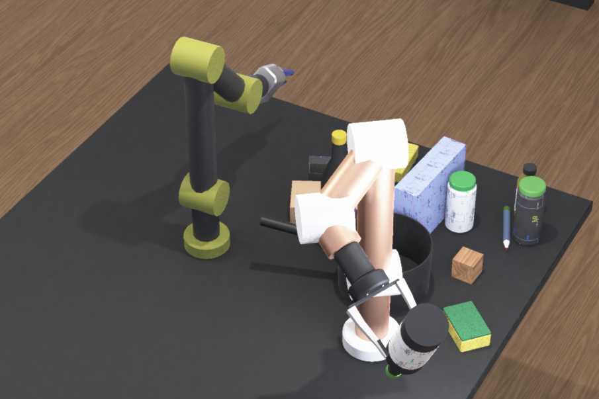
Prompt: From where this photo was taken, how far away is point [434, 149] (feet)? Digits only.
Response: 11

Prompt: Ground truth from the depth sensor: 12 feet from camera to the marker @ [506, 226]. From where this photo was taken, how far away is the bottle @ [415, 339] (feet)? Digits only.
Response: 9.1

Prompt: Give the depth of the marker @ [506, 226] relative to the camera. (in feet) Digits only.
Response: 12

